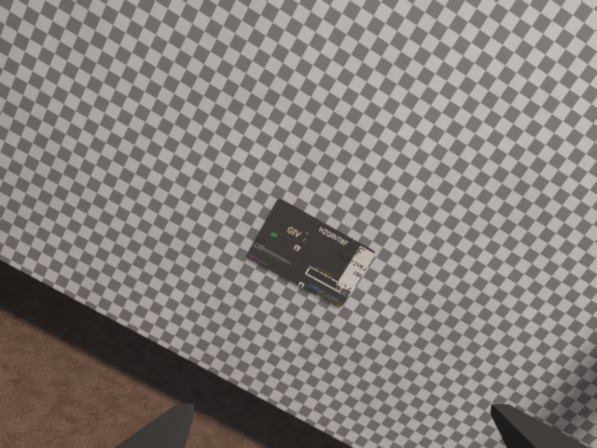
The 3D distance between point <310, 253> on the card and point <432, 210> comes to 9.7cm.
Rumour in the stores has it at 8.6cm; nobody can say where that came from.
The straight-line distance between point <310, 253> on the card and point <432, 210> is 9.7cm.
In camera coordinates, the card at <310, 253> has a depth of 30.6cm.
